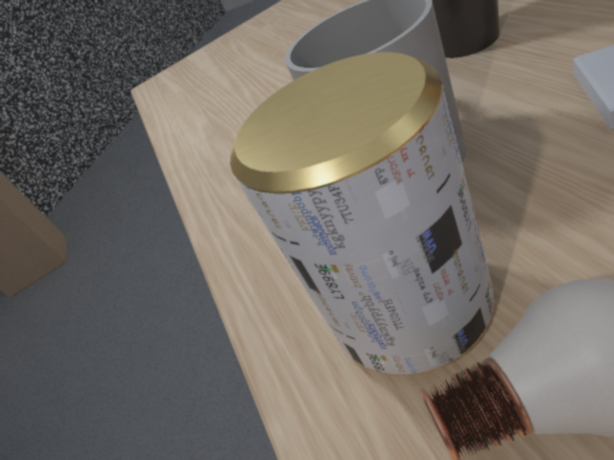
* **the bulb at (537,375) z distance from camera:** 0.139 m
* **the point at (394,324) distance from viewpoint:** 0.171 m
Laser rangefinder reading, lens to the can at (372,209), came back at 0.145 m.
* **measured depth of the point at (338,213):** 0.145 m
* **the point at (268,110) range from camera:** 0.181 m
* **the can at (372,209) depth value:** 0.145 m
